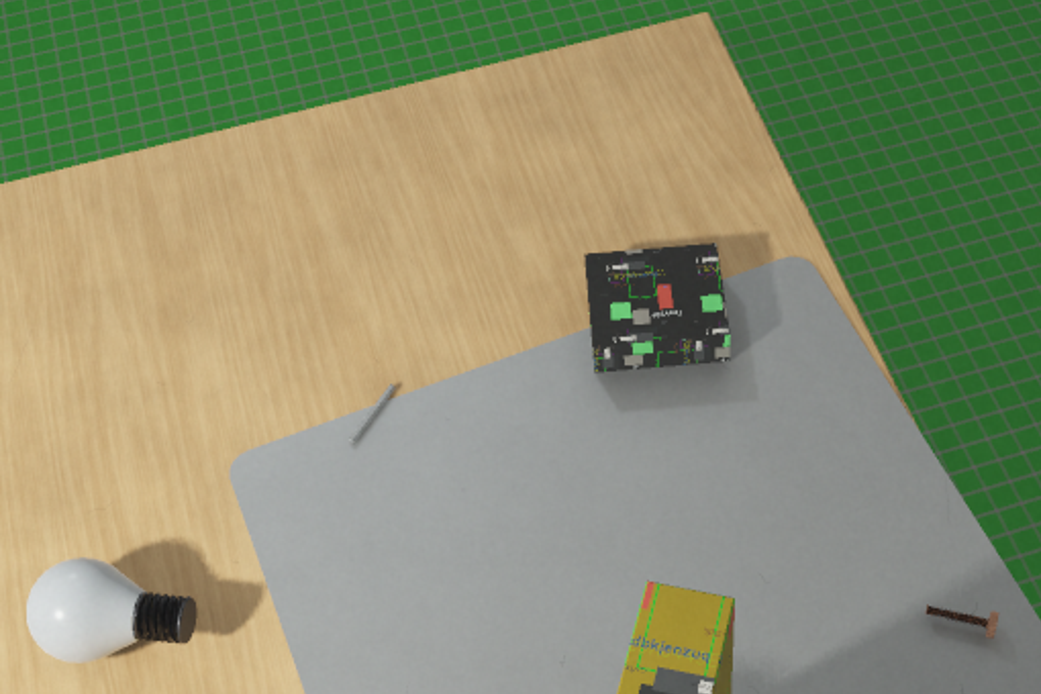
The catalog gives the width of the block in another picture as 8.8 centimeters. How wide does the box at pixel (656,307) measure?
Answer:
7.9 centimeters
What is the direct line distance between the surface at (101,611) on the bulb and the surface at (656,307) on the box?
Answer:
35.7 centimeters
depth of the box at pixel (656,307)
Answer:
102.4 centimeters
